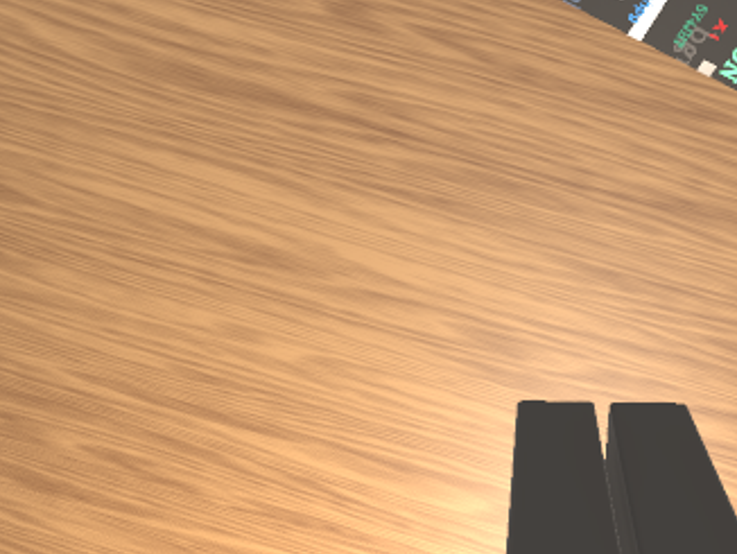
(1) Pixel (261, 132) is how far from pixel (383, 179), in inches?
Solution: 2.1 inches
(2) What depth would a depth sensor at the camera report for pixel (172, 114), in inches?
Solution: 17.2 inches
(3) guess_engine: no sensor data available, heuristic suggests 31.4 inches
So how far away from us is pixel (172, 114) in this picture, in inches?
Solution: 17.2 inches
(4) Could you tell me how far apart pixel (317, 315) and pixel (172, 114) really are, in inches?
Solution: 4.4 inches
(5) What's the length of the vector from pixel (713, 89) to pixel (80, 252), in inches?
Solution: 11.3 inches
